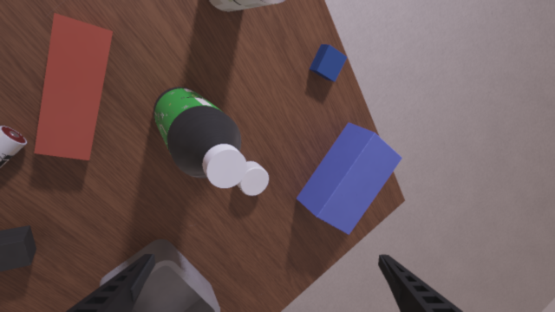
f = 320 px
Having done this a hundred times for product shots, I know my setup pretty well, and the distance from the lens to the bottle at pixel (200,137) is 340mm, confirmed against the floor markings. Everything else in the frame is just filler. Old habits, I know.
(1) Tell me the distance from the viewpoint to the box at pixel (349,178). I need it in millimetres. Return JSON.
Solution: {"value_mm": 634}
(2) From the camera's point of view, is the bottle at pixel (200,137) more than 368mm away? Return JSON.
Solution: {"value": false}
